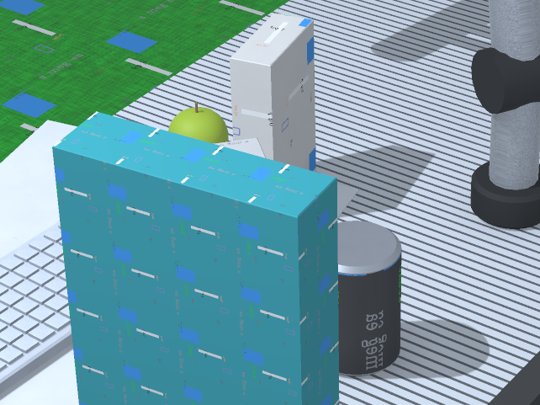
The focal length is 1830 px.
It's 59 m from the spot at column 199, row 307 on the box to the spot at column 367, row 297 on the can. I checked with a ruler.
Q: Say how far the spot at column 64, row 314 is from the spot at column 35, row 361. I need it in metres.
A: Around 0.06 m, point to point.
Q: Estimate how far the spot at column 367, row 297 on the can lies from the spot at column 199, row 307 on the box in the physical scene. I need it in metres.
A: 59 m can't be right. It looks like about 0.23 m.
